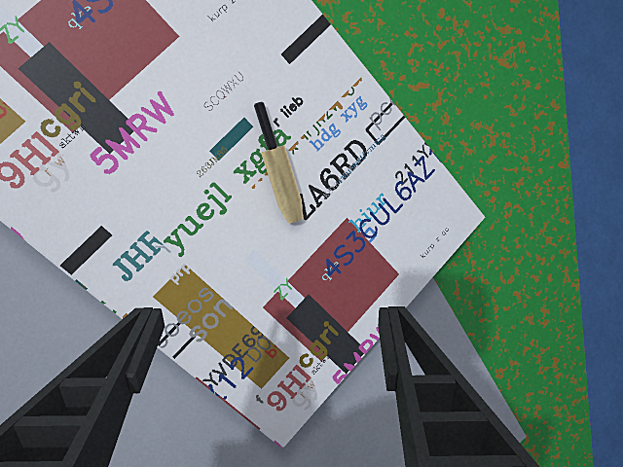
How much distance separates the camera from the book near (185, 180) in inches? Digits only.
8

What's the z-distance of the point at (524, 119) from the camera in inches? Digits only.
11

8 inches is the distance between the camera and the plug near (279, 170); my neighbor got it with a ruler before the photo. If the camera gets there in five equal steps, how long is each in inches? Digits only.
1.6

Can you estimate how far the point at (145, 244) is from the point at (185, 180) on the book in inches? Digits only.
1.1

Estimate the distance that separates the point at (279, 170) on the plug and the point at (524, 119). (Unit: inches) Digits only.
5.9

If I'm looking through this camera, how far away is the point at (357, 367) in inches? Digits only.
10.4

